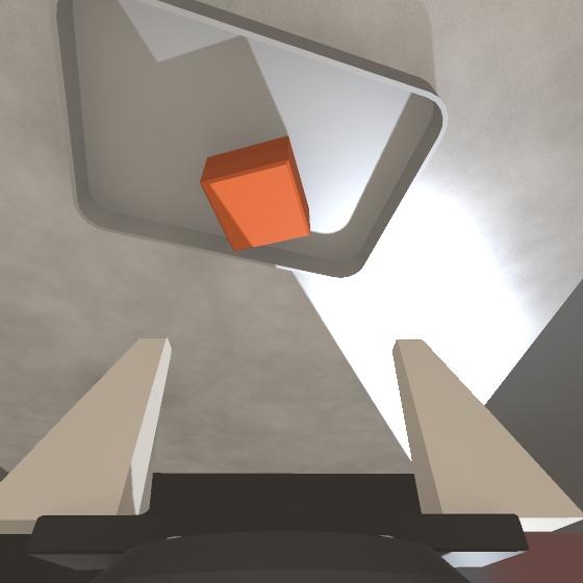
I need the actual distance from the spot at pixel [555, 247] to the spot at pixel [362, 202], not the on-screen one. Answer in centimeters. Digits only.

13.1

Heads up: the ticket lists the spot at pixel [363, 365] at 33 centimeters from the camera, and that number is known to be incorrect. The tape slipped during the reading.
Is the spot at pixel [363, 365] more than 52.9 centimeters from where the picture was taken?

no

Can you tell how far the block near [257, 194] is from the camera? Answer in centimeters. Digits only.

18.2

